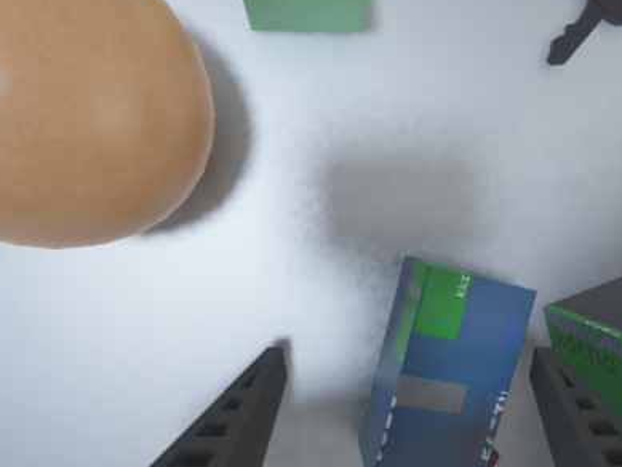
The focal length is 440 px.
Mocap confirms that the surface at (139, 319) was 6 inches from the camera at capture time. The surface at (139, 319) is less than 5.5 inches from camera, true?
No
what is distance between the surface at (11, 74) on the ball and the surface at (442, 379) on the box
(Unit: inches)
~4.5 inches
